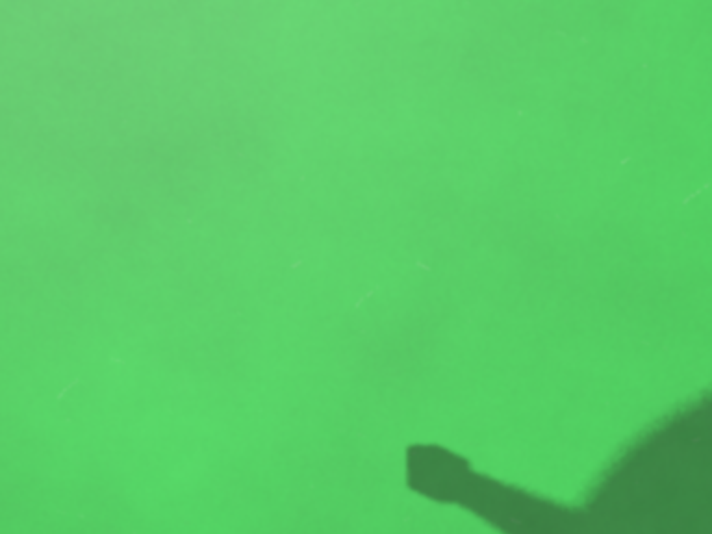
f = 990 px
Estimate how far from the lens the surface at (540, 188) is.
Roughly 152mm
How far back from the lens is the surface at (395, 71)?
Roughly 146mm
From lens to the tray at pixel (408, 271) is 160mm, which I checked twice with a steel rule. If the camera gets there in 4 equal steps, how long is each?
40mm
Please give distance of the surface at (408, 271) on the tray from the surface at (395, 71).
Roughly 33mm
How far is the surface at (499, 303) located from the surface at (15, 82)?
Roughly 82mm
